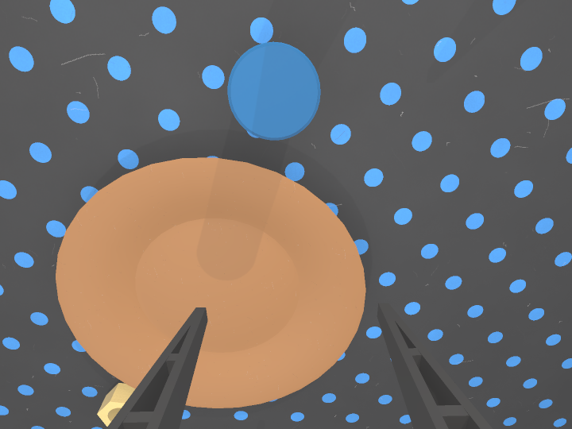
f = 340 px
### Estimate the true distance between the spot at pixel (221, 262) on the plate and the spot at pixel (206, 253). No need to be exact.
About 1 cm

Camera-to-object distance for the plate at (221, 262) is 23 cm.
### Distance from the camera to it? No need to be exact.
23 cm

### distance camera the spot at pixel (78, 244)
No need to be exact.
About 21 cm

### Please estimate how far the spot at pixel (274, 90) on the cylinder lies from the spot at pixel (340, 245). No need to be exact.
About 12 cm

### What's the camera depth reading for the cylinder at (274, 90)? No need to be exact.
About 12 cm

